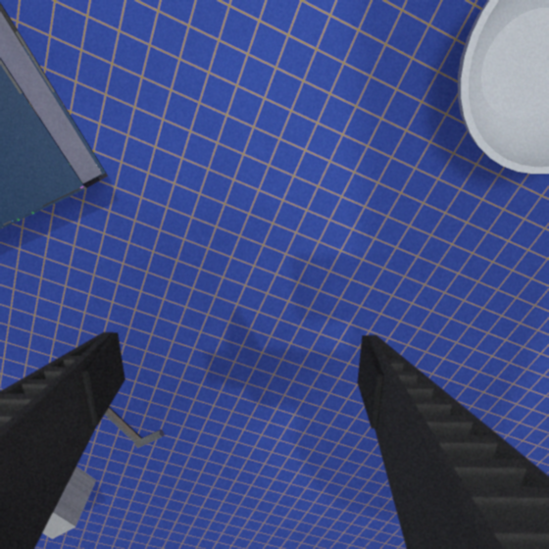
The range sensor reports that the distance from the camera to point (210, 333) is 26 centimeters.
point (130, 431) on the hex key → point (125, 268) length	14 centimeters.
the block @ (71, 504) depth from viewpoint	30 centimeters.
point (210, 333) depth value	26 centimeters.
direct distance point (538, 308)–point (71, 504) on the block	37 centimeters.
